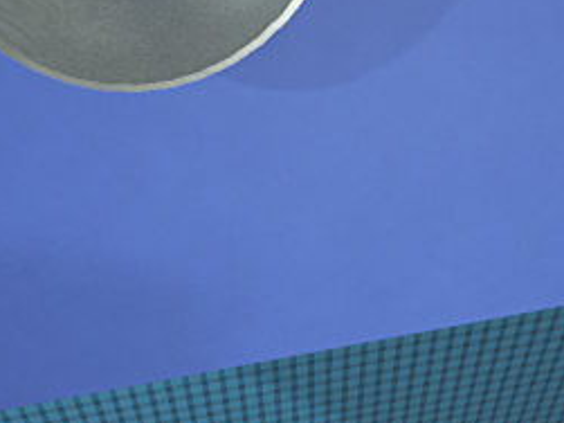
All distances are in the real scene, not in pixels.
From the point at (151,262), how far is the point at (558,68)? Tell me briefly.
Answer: My estimate is 22.9 cm.
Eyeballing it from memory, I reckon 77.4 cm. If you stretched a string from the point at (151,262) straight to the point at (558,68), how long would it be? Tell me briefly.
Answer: Somewhere around 22.9 cm.
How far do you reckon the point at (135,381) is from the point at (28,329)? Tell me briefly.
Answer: ~8.3 cm
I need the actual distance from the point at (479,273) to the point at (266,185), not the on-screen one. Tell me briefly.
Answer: Close to 16.2 cm.
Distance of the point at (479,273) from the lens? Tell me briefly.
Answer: Its depth is about 44.4 cm.
